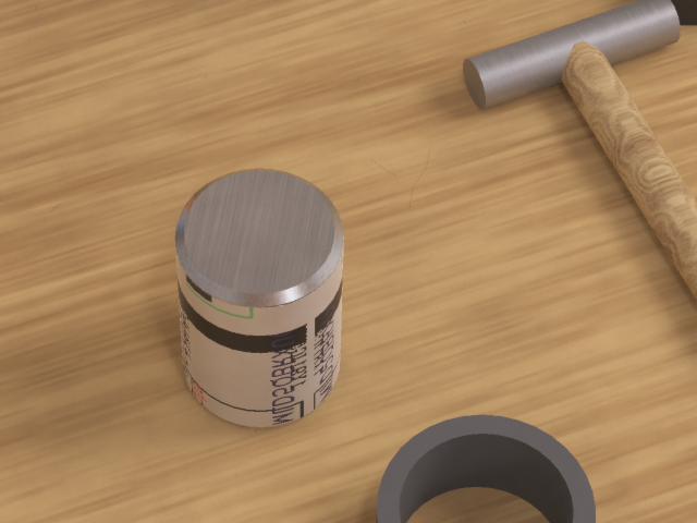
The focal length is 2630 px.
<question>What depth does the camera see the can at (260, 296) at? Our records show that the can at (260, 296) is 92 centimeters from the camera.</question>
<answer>92 centimeters</answer>
